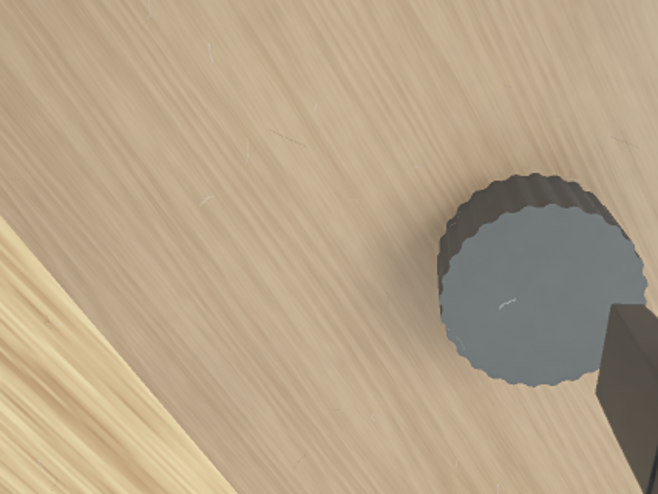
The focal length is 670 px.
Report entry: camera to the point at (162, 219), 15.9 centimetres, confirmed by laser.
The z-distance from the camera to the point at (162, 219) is 15.9 centimetres.
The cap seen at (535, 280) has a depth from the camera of 13.1 centimetres.
